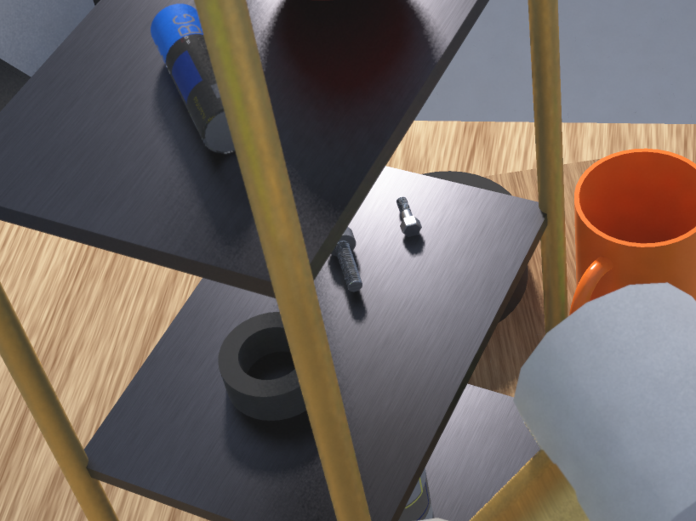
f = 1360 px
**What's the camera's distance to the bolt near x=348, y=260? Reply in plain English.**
About 69.3 cm from the camera.

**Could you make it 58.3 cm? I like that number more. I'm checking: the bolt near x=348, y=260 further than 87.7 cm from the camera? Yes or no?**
No.

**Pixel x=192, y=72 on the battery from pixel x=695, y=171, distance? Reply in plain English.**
~42.8 cm

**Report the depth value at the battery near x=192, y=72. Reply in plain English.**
Close to 50.2 cm.

